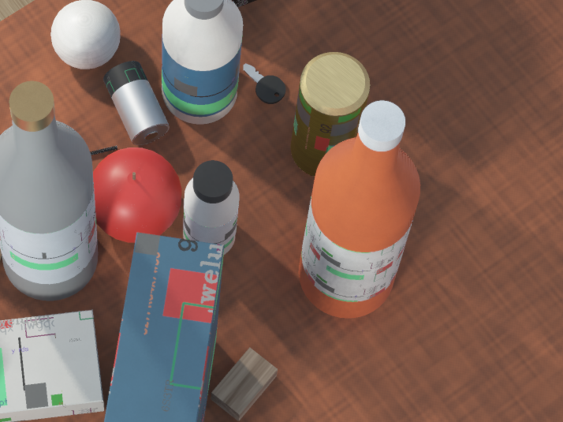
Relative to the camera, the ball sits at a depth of 1.77 meters.
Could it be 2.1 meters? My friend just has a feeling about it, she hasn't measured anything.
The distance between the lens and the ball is 1.77 meters.
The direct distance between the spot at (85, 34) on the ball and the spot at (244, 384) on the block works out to 0.31 meters.
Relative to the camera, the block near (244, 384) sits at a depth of 1.69 meters.
